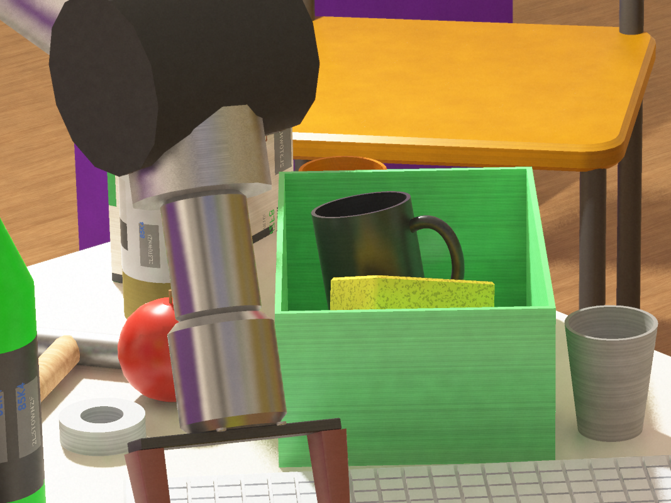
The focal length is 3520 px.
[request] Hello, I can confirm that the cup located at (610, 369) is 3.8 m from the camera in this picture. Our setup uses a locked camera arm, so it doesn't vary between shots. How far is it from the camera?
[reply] 3.8 m
